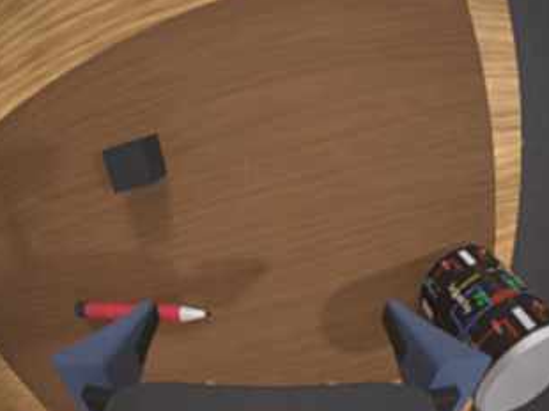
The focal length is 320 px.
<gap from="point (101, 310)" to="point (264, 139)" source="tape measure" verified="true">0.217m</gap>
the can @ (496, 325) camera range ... 0.164m
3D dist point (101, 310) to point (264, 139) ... 0.217m
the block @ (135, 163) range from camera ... 0.203m
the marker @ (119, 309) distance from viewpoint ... 0.265m
